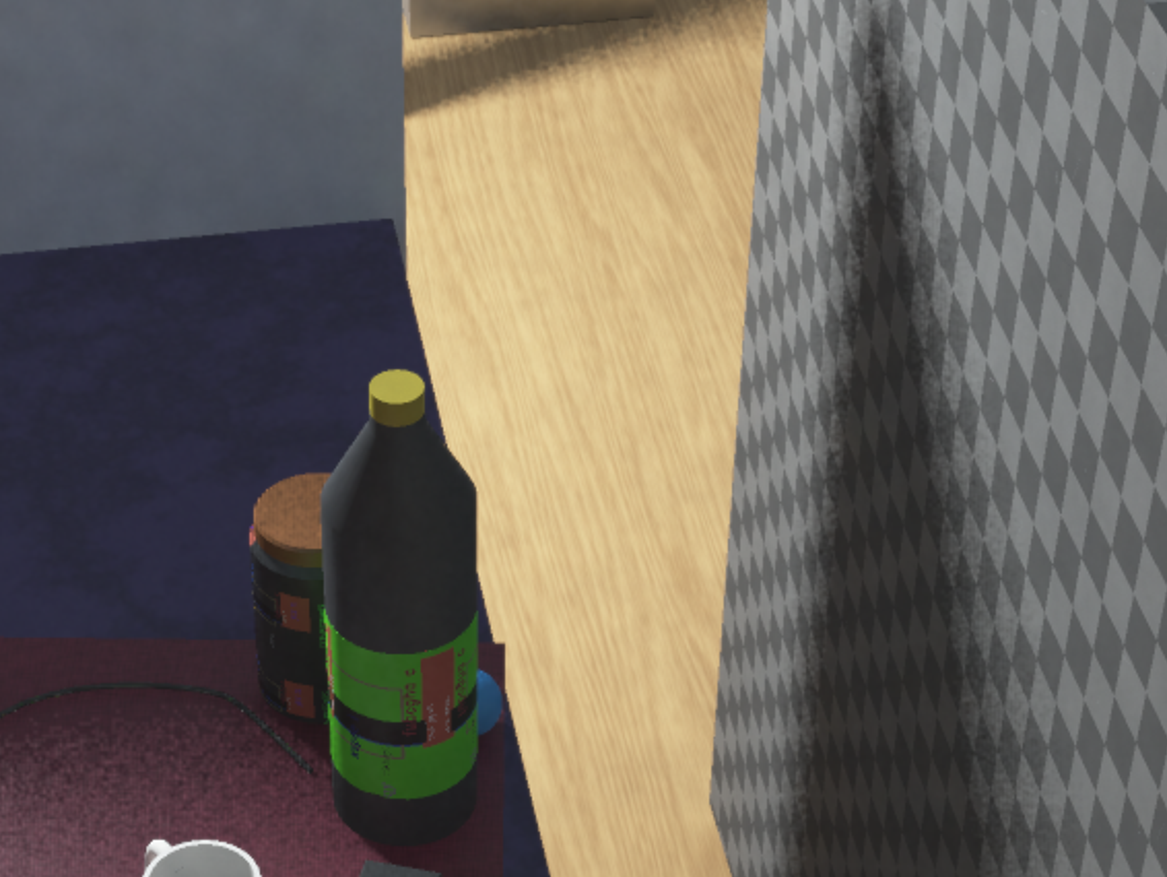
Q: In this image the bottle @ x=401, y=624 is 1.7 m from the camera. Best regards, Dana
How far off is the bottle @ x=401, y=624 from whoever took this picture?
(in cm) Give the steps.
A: Distance = 170.0 cm (as stated)
No estimate is needed, so the answer is 170.0 cm.
